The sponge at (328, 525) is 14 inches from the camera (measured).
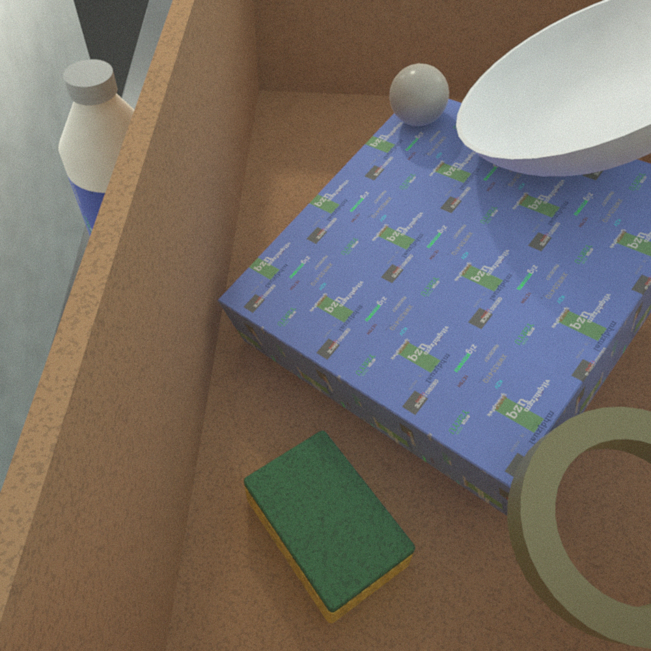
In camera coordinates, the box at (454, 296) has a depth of 14.9 inches.
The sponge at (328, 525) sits 14 inches from the camera.
